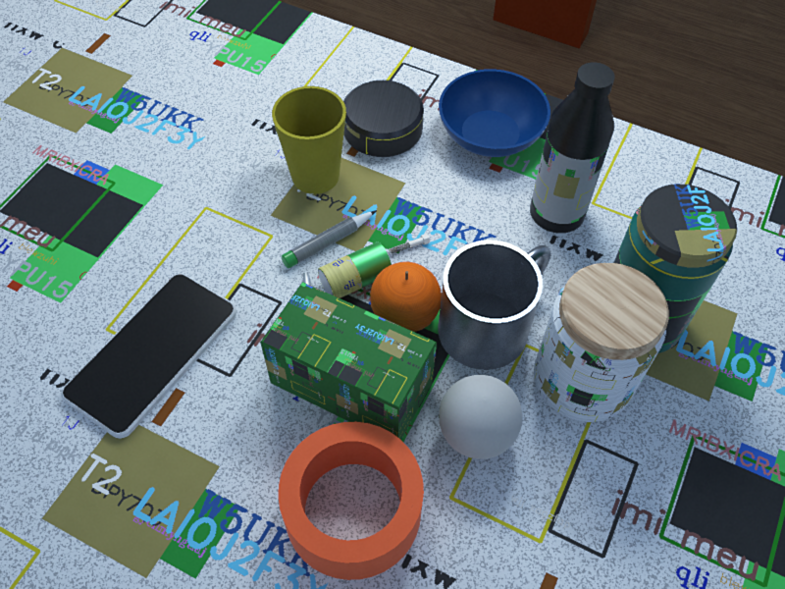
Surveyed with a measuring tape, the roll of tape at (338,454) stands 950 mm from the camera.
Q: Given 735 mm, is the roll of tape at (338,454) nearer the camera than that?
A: no
